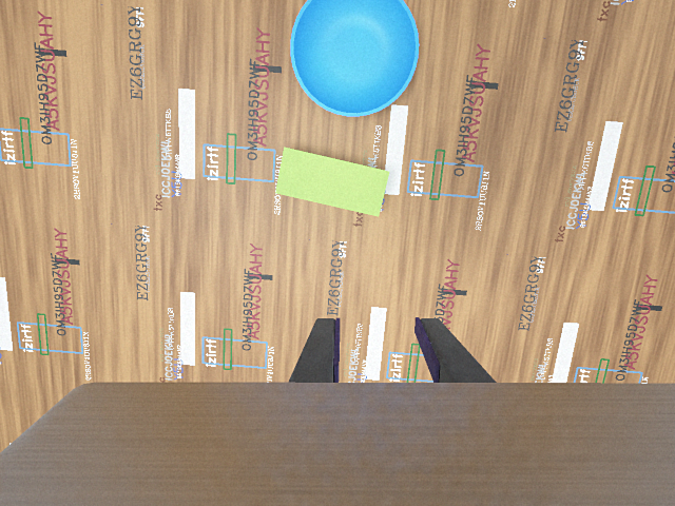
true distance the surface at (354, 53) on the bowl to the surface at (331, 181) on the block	12.2 centimetres
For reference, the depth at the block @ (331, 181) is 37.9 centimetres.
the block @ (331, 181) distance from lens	37.9 centimetres
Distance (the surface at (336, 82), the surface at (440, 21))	10.9 centimetres
